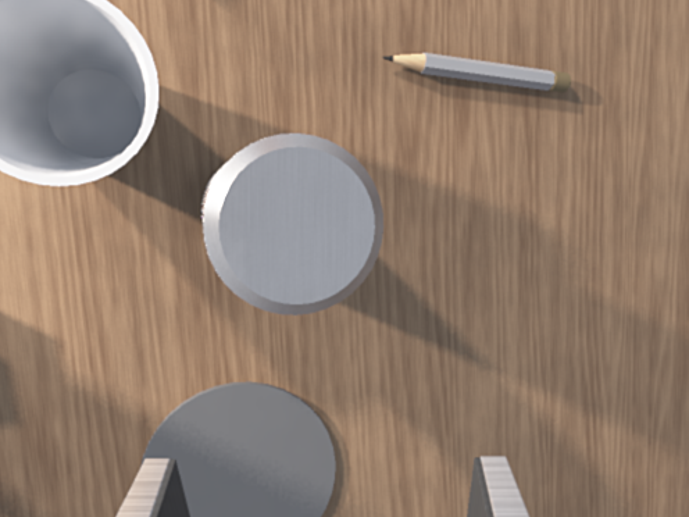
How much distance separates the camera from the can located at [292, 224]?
It's roughly 16.7 centimetres from the lens.
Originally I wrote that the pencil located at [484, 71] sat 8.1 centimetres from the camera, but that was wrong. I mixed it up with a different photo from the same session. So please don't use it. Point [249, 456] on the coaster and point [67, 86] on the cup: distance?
That's roughly 20 centimetres.
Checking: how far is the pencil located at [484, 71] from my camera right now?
Around 30.7 centimetres.
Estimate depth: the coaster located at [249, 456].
Depth: 30.6 centimetres.
